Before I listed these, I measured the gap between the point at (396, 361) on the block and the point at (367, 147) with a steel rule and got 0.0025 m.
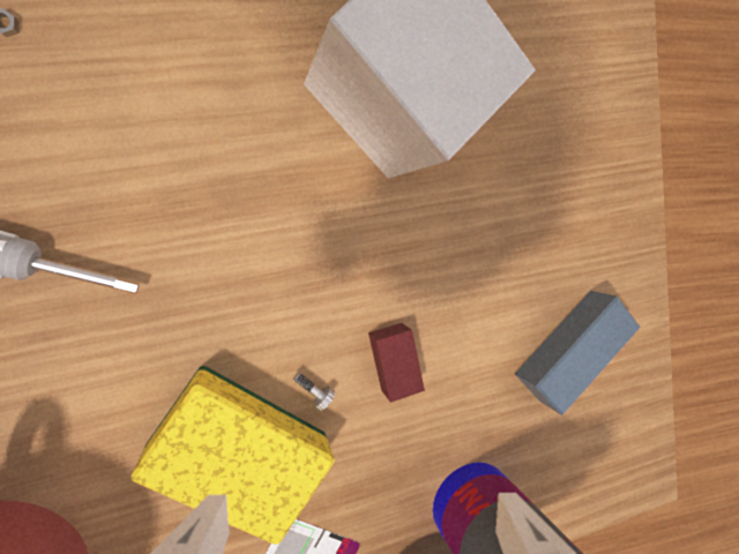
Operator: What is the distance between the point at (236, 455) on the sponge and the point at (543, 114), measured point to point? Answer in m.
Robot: ~0.267 m
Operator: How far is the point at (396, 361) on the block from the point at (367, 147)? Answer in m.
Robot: I think there's been a mix-up: it looks like 0.121 m, not 0.0025 m.
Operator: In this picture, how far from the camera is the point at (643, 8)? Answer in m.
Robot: ~0.29 m
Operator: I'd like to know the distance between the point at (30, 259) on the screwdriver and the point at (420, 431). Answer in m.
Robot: ~0.232 m
